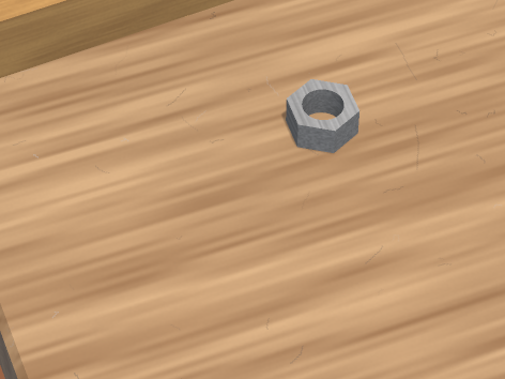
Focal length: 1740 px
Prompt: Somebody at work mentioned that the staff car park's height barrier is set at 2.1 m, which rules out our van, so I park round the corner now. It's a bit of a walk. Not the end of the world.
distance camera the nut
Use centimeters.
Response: 43.7 cm.

